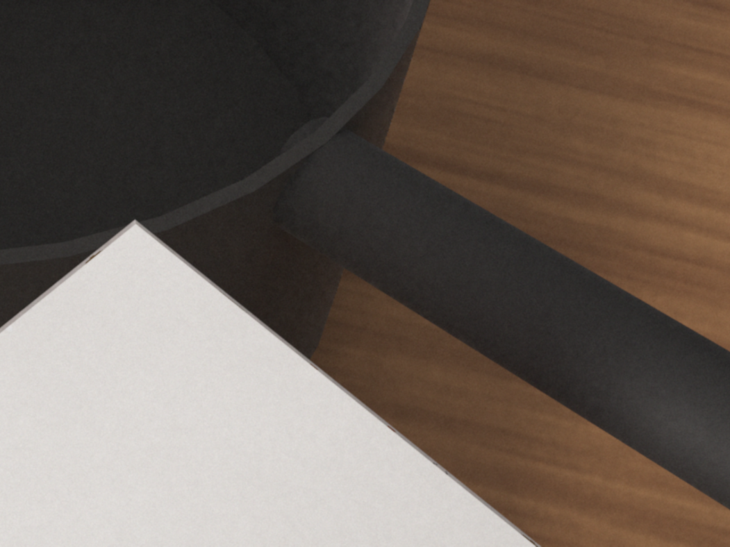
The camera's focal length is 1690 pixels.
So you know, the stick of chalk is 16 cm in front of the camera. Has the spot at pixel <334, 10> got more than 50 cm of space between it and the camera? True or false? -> false
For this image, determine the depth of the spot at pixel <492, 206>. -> 44.4 cm
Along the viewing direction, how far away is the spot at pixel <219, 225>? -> 29.1 cm
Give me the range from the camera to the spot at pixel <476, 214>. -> 28.7 cm
